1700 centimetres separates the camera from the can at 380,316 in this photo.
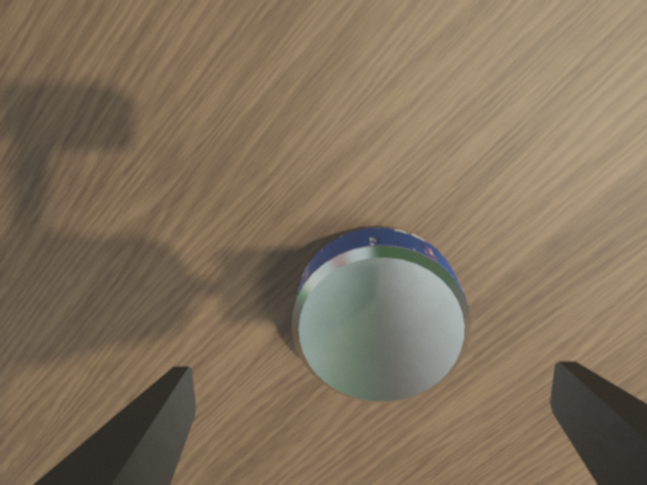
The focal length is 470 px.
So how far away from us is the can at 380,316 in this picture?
I think there's been a mix-up: it looks like 21.9 centimetres, not 1700 centimetres.
